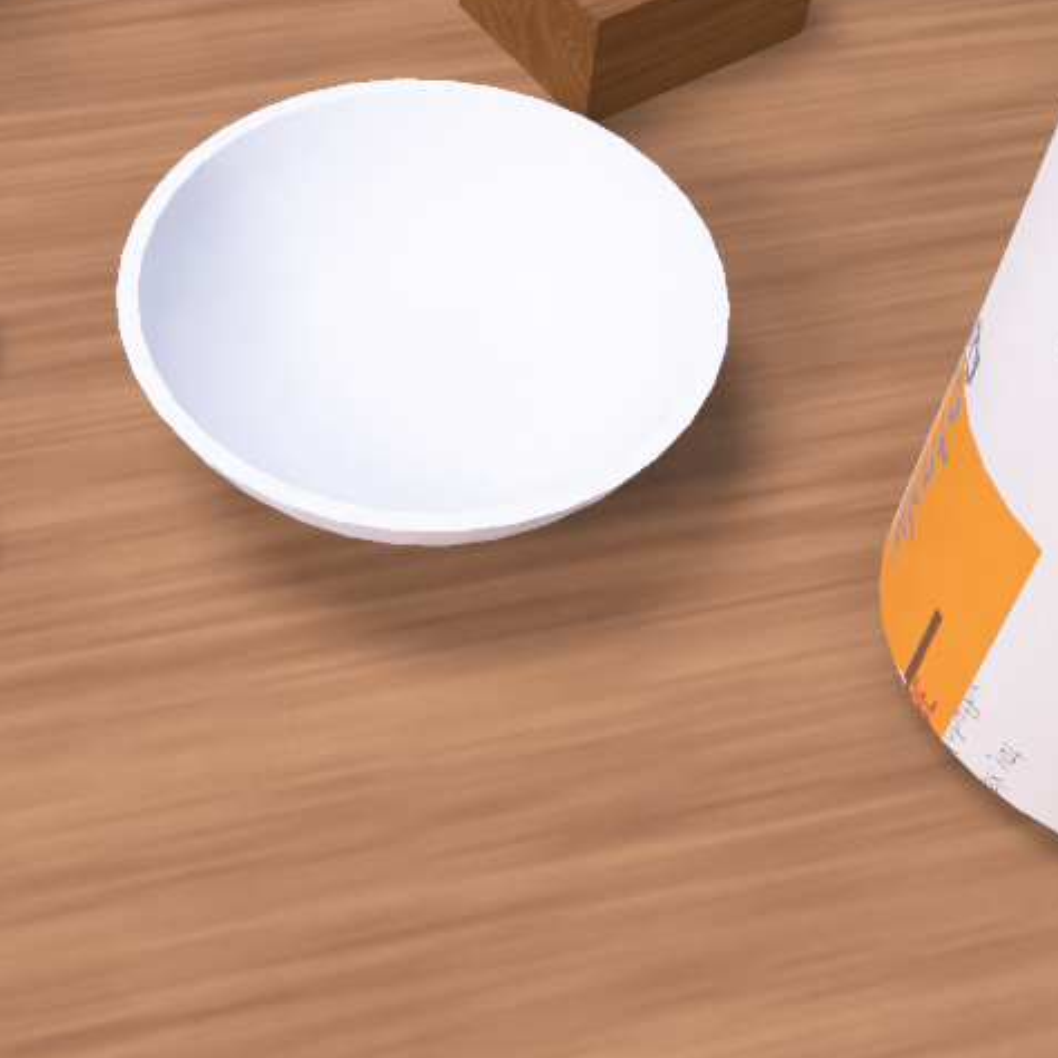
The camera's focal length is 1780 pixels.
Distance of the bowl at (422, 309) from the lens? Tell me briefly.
Measured from the camera, the bowl at (422, 309) is 29.7 cm away.
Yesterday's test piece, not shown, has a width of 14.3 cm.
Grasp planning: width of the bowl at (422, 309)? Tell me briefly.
For the bowl at (422, 309), the width is 9 cm.
